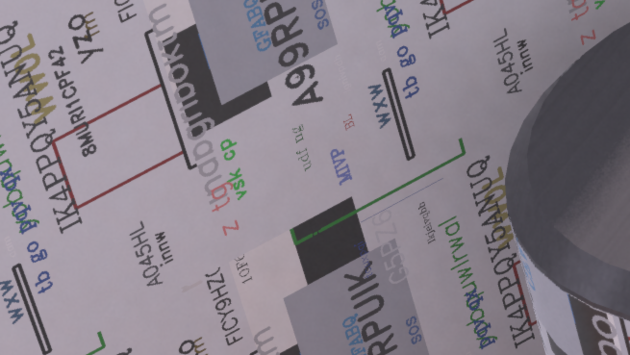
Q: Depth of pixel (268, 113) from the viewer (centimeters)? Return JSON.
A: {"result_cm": 64.2}
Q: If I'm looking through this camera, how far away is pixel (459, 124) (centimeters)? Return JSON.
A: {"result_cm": 66}
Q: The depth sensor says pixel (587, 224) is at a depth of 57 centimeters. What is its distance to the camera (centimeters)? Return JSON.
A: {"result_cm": 57}
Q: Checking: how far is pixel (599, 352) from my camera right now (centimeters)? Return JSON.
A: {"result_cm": 57}
